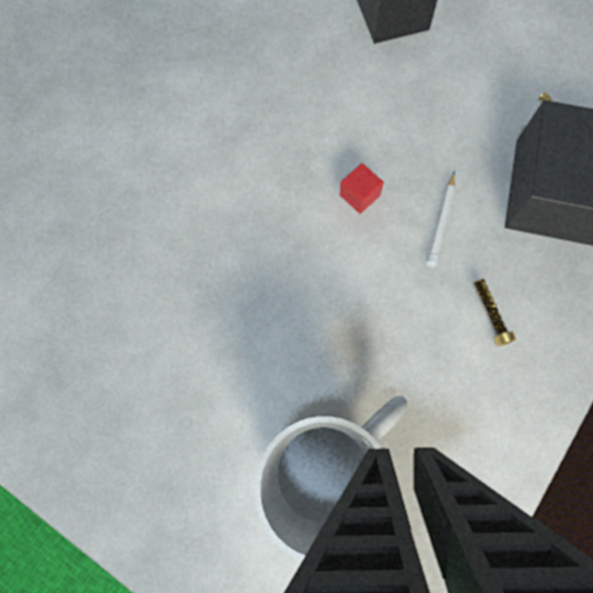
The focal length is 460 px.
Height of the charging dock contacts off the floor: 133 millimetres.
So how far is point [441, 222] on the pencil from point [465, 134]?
98 millimetres
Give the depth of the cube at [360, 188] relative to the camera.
385 millimetres
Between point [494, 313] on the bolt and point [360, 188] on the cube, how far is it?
150 millimetres
